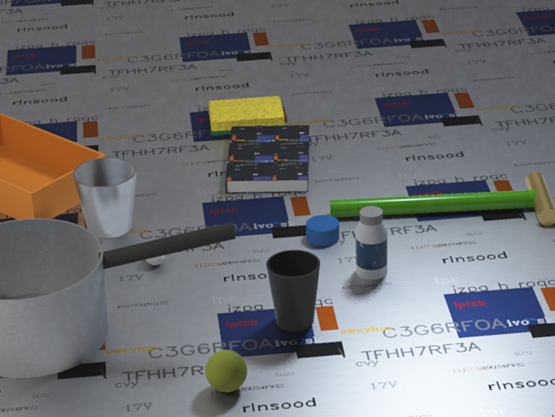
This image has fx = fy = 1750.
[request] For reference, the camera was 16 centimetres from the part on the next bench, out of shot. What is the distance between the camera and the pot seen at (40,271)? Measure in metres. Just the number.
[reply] 2.32
